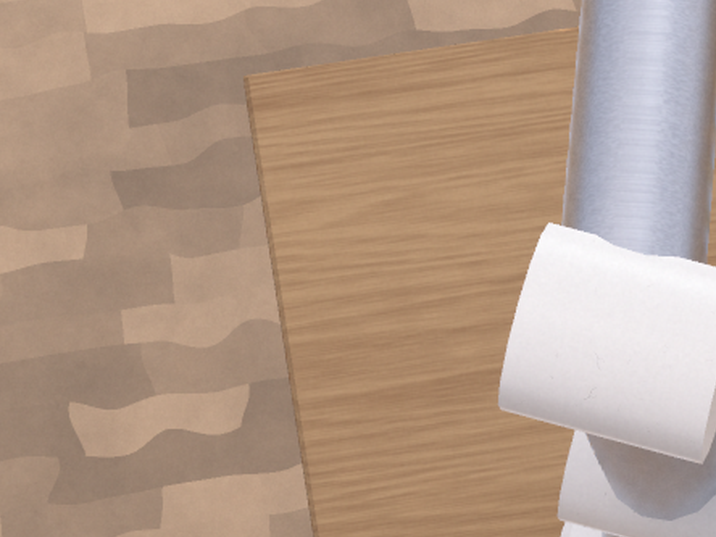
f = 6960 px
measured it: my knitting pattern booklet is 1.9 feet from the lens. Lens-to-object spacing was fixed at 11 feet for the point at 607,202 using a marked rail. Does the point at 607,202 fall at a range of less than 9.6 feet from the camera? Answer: no
